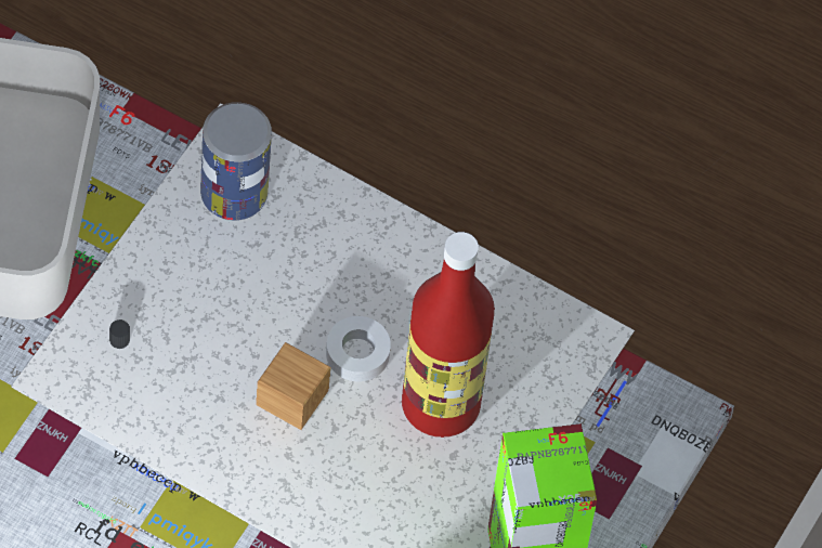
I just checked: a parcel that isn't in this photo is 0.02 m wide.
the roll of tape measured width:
0.06 m.
